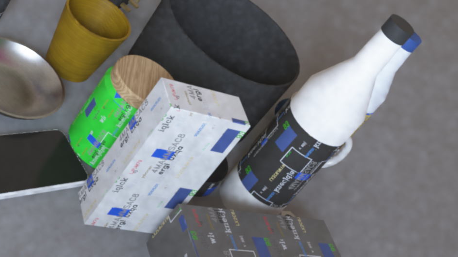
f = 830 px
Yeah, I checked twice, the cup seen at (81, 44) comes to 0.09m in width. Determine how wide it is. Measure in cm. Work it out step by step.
Physical size: about 9.0 cm (as stated)
So the width is 9.0 cm.
